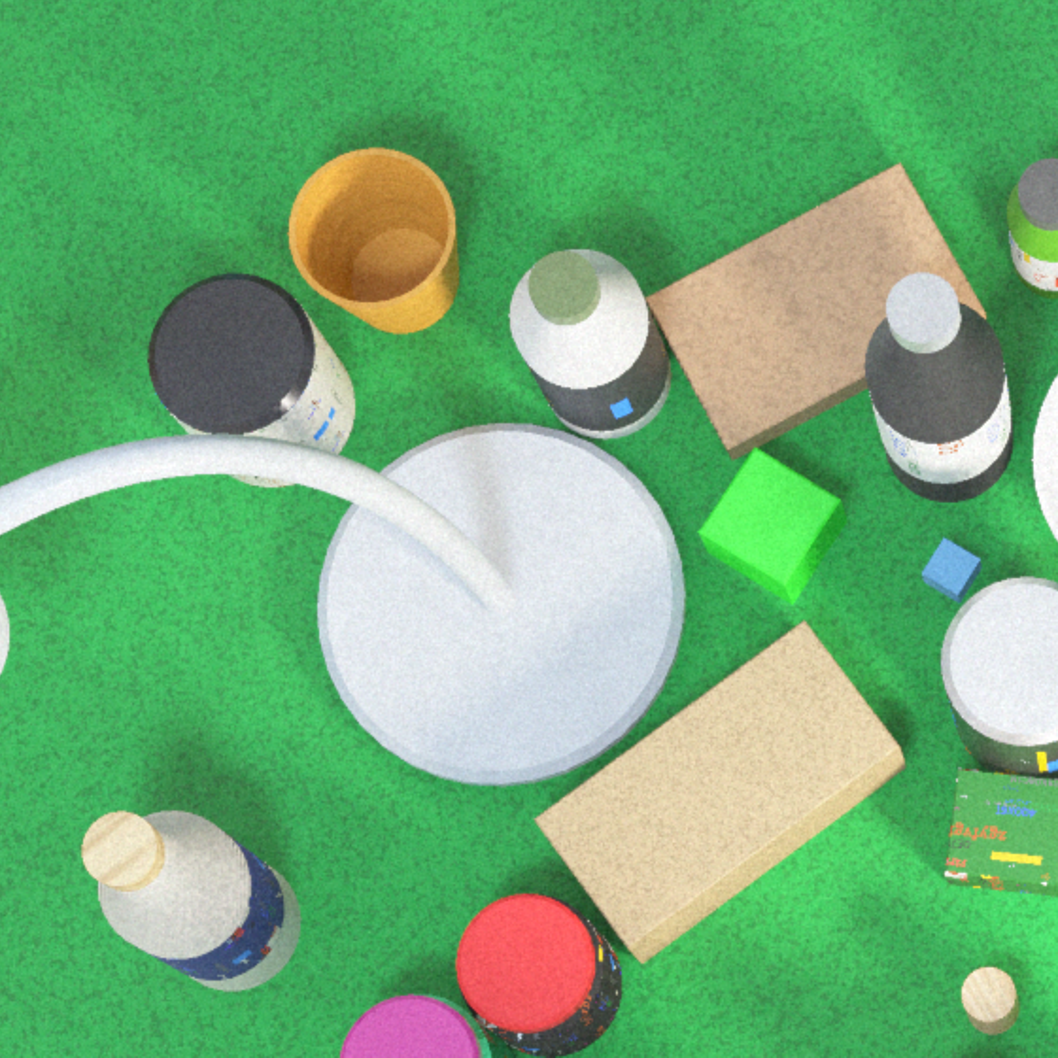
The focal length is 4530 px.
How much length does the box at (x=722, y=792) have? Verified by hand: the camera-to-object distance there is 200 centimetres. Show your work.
Depth = 200.0 cm (from the question)
Edges: (588, 891), (856, 692)
Size in pixels = sqrt((856 - 588)^2 + (891 - 692)^2) = 334 px
True size = depth * size in pixels / focal length = 200.0 * 334 / 4530 = 14.7 cm
